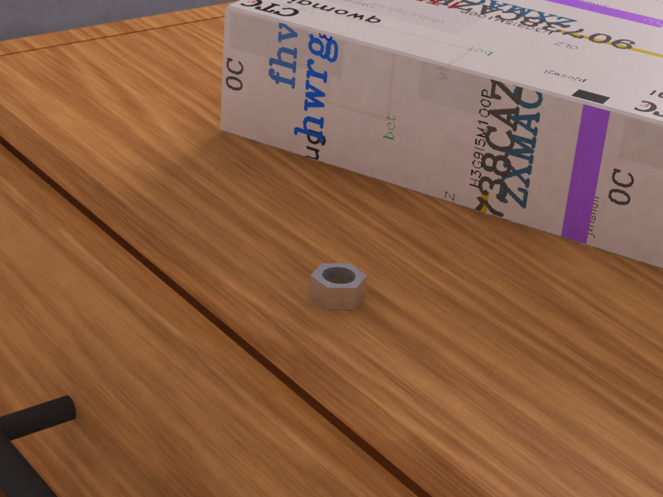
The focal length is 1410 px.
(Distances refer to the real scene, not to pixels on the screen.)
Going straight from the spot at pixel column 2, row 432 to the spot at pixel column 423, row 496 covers 16.4 cm.
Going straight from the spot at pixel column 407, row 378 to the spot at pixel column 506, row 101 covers 10 cm.
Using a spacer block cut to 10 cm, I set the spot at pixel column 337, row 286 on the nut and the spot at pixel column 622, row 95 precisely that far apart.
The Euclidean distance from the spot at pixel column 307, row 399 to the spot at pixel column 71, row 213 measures 16.8 cm.
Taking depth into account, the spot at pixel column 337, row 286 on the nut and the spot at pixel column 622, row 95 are 10 cm apart.
